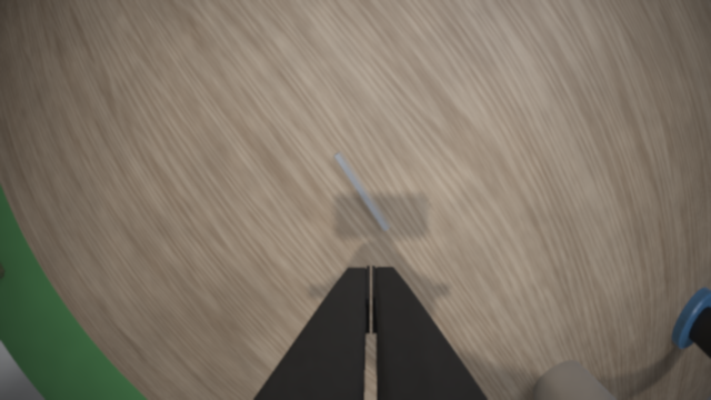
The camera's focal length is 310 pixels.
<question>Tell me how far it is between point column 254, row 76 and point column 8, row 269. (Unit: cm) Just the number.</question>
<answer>273.3</answer>
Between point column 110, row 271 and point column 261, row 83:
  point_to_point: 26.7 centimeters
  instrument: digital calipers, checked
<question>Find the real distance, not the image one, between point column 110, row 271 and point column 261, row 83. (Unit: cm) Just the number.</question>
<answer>26.7</answer>
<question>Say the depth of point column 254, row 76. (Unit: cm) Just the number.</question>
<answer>20.8</answer>
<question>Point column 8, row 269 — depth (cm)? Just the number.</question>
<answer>127.2</answer>
